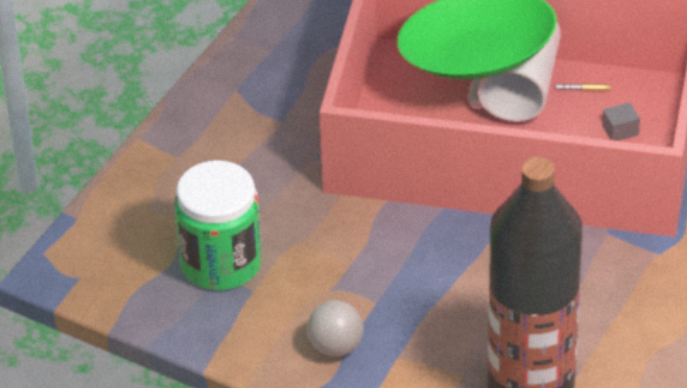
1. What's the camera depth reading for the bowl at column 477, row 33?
3.19 m
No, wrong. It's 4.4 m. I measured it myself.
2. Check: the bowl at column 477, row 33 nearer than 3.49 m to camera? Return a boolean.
false
